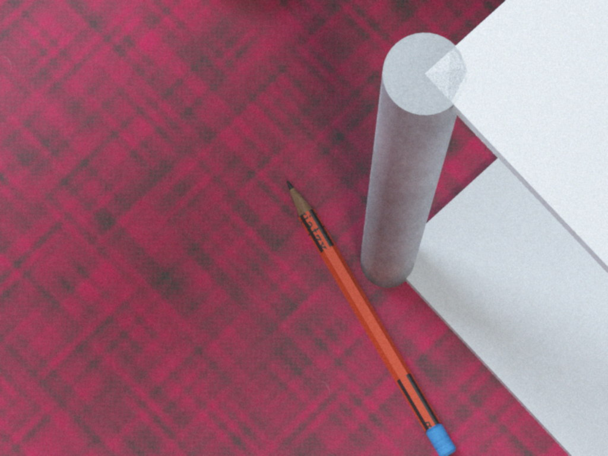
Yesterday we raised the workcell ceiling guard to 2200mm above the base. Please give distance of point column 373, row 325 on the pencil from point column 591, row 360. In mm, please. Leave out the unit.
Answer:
87
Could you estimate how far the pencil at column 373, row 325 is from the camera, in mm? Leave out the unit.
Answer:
878
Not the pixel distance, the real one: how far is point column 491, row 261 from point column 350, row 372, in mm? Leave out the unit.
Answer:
71
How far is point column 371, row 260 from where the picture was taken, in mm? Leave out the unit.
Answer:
836
